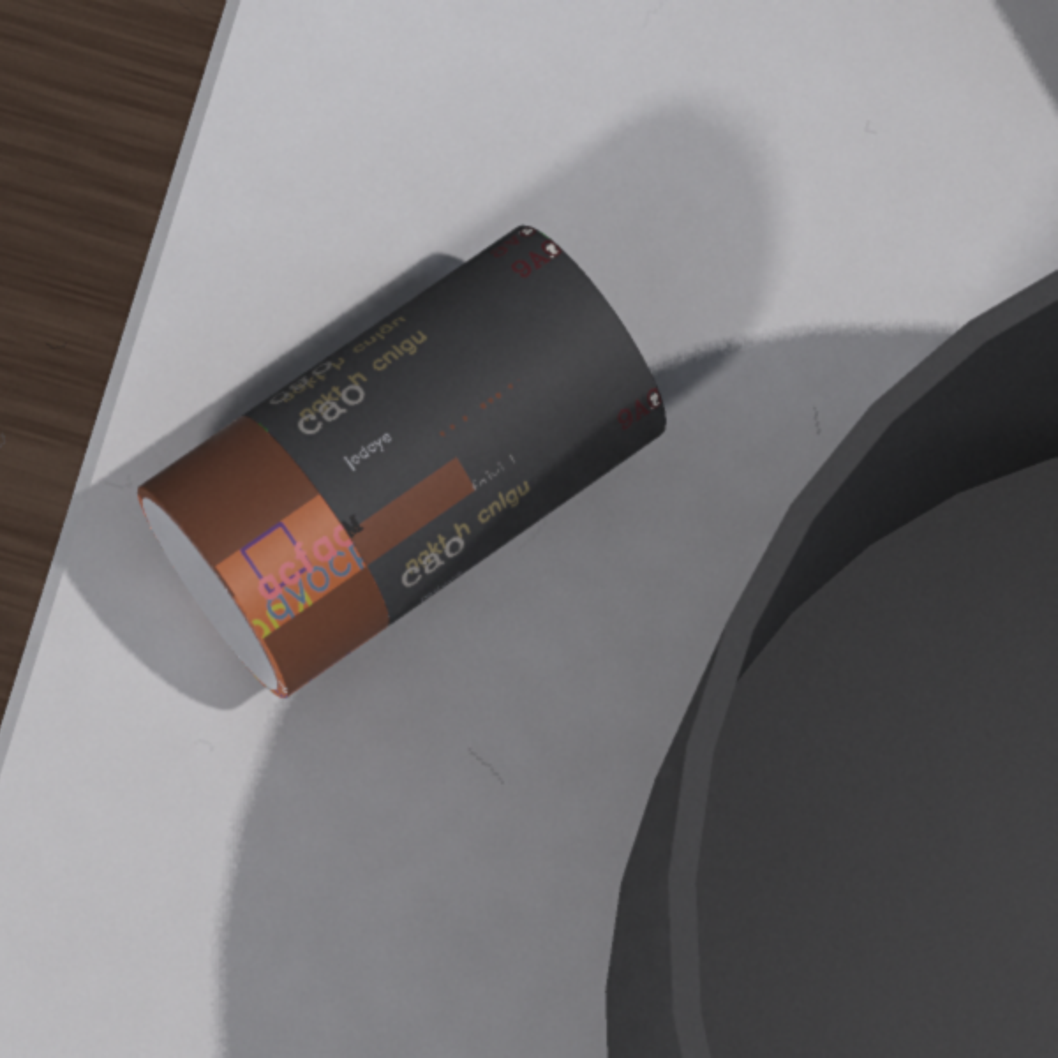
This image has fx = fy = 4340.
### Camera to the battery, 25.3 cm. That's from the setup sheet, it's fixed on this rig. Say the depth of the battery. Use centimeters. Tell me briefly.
According to the information above, 25.3 cm.

